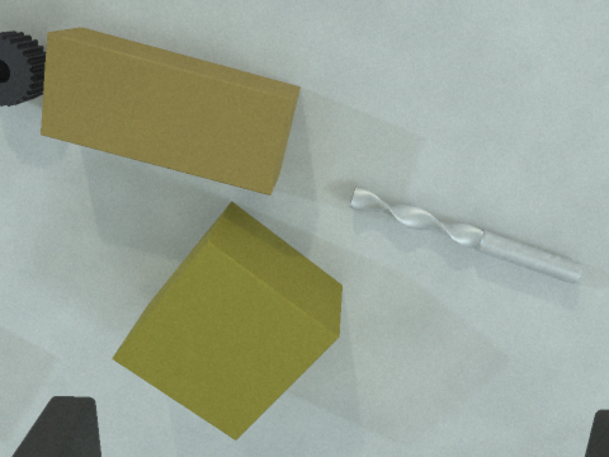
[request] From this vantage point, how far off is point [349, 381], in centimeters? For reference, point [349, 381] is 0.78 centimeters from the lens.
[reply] I think there's been a mix-up: it looks like 28.4 centimeters, not 0.78 centimeters.
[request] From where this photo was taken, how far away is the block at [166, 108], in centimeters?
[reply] about 21.1 centimeters
